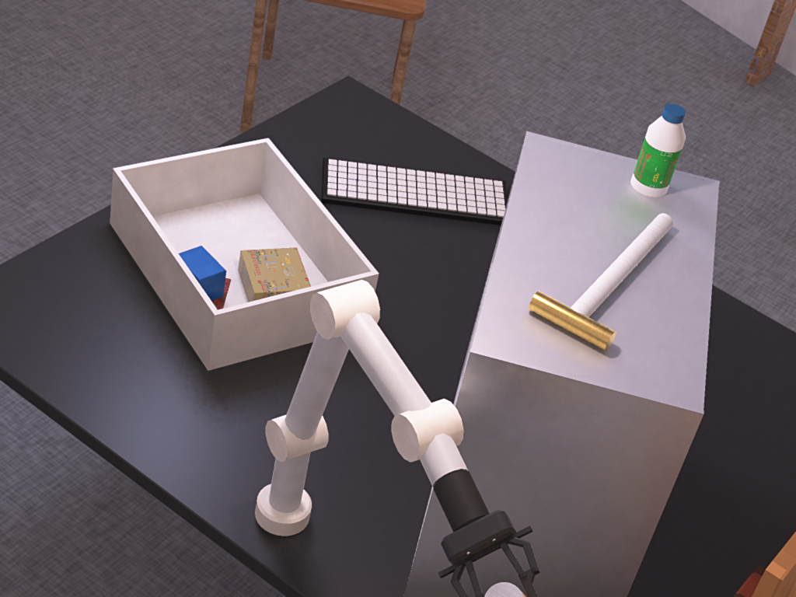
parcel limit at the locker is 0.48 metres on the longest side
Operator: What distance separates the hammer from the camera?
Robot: about 1.94 metres
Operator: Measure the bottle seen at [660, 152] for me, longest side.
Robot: about 0.14 metres
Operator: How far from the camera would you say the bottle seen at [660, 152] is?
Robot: about 2.11 metres
